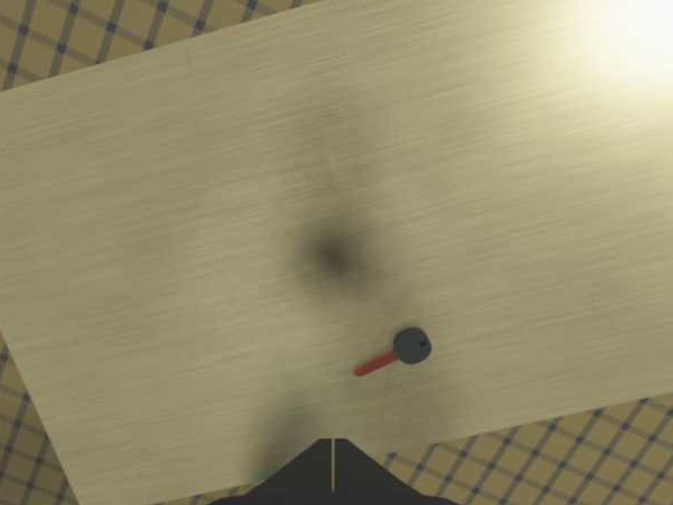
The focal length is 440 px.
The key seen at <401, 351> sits 253 mm from the camera.
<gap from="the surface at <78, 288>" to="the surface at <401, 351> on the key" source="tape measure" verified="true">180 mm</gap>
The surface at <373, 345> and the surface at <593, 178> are 143 mm apart.
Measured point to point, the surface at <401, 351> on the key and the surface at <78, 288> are 180 mm apart.
